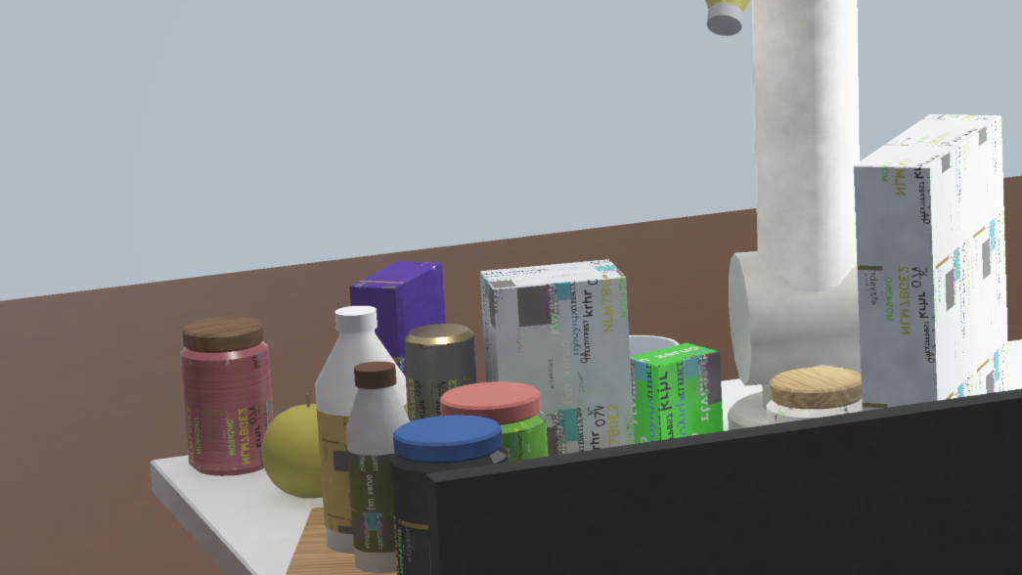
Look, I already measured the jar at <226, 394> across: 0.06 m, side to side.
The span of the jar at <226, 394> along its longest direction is 0.11 m.
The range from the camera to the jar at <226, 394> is 2.57 m.
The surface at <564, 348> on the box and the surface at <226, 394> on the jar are 0.27 m apart.
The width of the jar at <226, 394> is 0.06 m.
